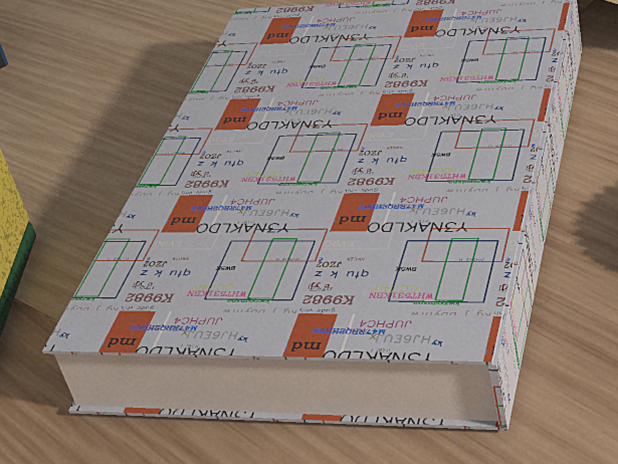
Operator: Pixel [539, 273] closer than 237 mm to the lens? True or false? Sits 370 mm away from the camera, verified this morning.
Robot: false
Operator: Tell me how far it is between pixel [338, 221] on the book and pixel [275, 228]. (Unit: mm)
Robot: ~17 mm
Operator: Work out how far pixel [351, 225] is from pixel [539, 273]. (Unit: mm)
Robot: ~52 mm
